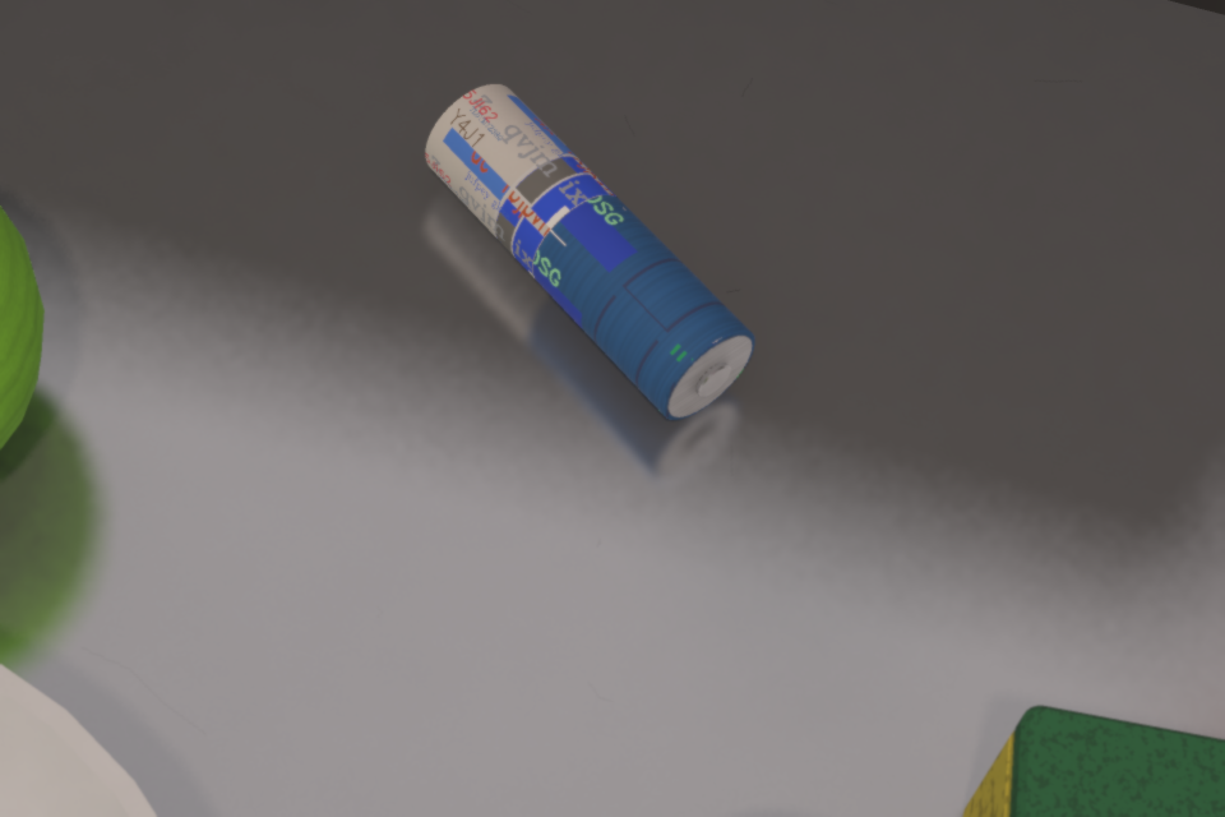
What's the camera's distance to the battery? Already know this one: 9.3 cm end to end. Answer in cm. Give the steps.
Physical span = 9.3 cm (given)
Edges: (448, 107), (724, 391)
Apparent span = √((724 − 448)² + (391 − 107)²) = 396 px
Focal length ≈ 1870 px
Distance = focal length × physical span / apparent span = 1870 × 9.3 / 396 = 43.9 cm
